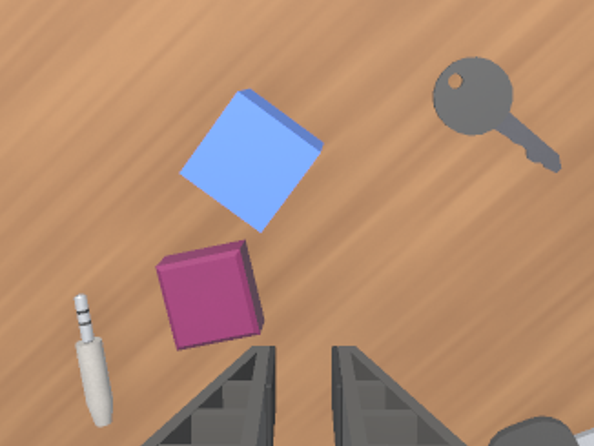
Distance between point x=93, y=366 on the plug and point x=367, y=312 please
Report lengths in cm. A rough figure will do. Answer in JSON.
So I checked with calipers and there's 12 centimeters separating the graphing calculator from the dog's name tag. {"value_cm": 8}
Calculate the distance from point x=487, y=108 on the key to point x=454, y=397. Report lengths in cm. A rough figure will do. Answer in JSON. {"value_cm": 8}
